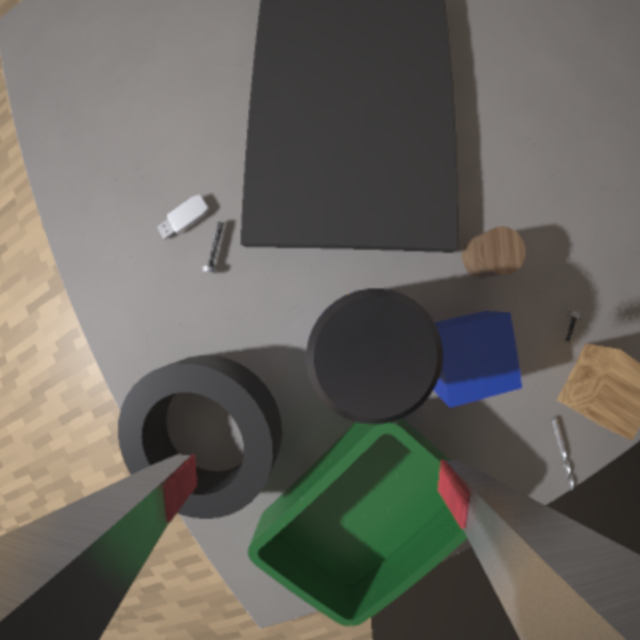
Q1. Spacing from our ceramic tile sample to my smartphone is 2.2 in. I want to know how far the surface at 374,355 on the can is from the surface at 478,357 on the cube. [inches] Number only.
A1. 4

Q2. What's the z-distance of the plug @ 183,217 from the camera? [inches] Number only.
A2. 12.6

